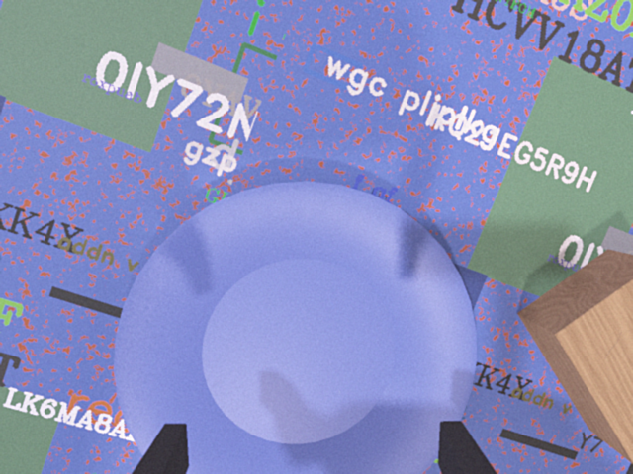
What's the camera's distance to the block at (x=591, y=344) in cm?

About 21.3cm

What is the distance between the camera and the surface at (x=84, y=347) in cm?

About 21.9cm

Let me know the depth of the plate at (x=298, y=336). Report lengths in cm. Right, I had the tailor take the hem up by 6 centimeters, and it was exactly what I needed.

About 22.6cm

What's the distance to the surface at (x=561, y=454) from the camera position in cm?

About 25.6cm

